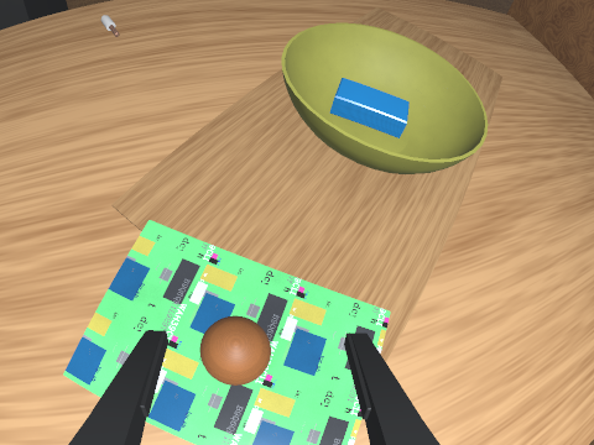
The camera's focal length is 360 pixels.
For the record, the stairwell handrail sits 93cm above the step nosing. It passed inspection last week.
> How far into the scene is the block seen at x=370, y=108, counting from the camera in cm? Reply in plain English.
31.7cm from the camera.
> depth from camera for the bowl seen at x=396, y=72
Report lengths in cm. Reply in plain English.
It's roughly 36.3cm from the lens.
